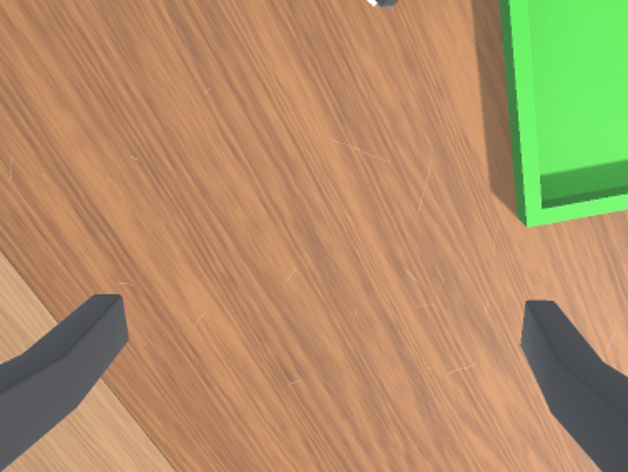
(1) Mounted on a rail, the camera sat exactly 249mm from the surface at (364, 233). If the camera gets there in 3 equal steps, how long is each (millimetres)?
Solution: Going by the figure you gave, it's 83mm.
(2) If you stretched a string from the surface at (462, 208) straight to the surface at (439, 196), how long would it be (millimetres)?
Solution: It comes to 11mm.
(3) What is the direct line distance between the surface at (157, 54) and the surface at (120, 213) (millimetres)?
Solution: It comes to 65mm.
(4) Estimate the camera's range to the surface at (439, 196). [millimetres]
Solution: It's 243mm away.
